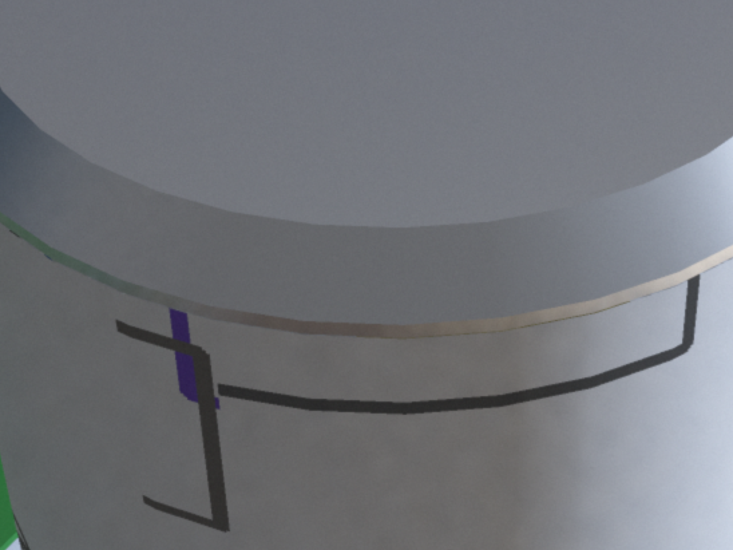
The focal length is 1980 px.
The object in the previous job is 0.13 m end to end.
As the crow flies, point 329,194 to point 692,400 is 0.028 m.
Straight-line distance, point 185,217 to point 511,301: 0.02 m.
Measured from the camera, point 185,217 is 0.118 m away.
